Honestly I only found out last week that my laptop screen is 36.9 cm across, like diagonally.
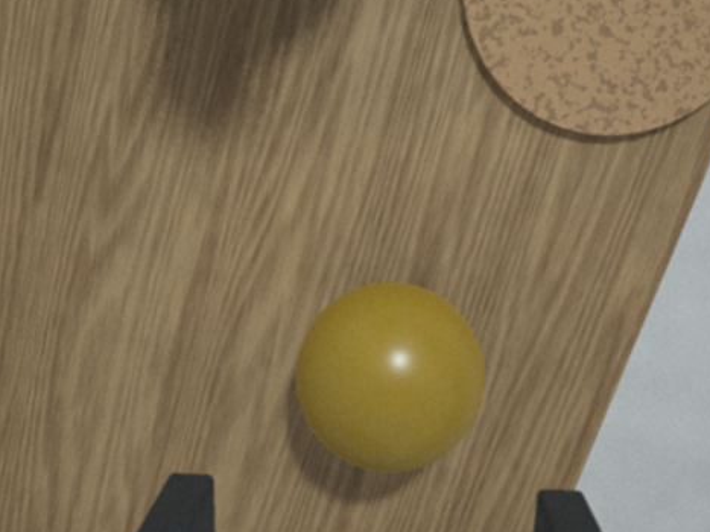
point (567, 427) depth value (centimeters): 24
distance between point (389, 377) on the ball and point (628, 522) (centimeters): 13.4
